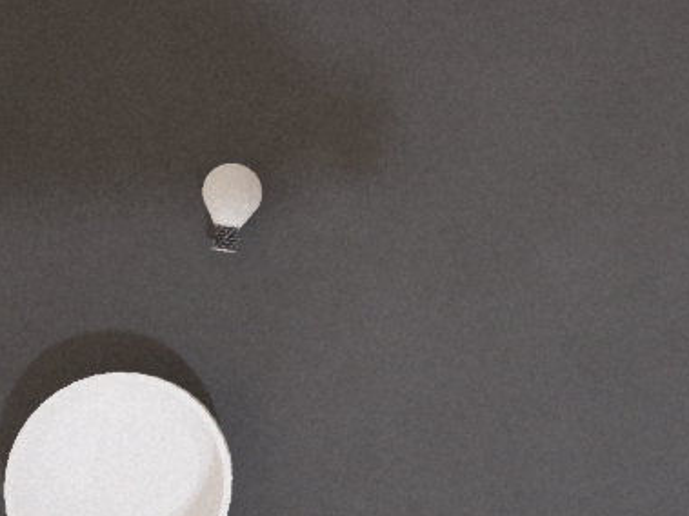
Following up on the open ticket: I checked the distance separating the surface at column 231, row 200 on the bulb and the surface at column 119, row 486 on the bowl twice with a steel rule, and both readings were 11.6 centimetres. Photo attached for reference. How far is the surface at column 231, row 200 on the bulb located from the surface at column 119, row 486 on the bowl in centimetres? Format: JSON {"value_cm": 11.6}
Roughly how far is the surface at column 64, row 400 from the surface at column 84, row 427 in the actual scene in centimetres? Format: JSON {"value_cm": 2}
